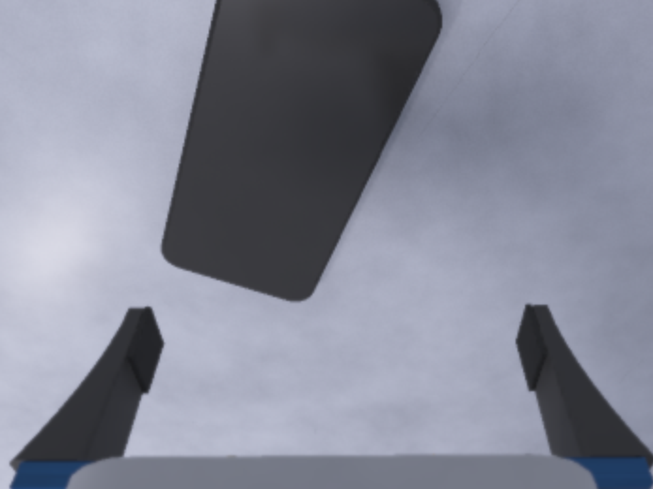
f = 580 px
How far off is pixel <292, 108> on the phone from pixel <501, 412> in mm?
Approximately 223 mm.
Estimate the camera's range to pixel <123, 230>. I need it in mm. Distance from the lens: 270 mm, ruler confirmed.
That's 270 mm.
